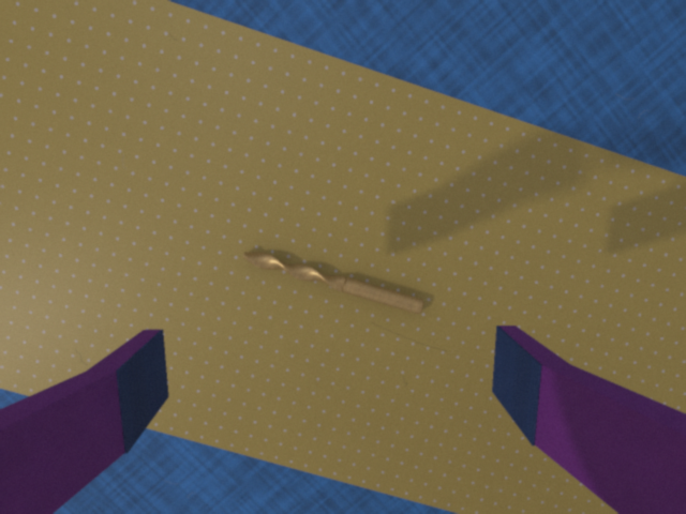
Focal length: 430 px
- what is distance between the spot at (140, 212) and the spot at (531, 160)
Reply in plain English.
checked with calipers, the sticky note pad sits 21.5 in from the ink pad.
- Around 8.2 in, point to point.
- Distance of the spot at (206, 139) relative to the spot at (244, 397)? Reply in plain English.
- Just about 5.7 in.
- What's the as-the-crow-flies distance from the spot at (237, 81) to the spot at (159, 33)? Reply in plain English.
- It comes to 1.7 in.
